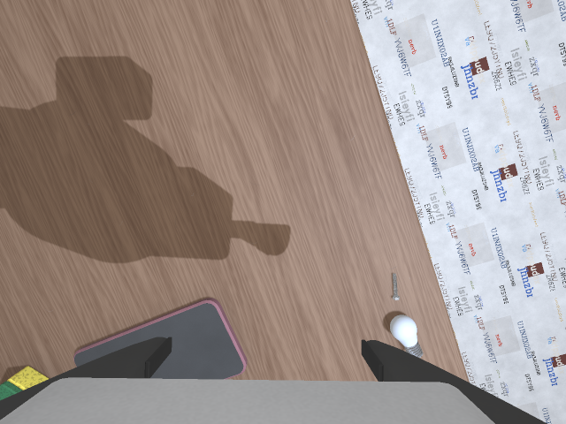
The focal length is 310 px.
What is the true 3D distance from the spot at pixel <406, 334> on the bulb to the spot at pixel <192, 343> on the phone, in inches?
Looks like 7 in.
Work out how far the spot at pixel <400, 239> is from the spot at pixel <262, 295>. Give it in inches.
Approximately 4.9 in.
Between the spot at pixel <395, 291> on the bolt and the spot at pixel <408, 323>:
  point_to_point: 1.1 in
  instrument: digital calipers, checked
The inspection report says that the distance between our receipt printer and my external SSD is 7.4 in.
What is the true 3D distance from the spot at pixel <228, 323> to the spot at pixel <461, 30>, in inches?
52.1 in
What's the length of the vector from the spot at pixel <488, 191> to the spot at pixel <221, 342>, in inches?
It comes to 49.4 in.
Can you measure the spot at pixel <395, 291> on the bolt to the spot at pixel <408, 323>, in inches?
I get 1.1 in.
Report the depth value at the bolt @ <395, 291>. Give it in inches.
The camera is 10.7 in from the bolt @ <395, 291>.
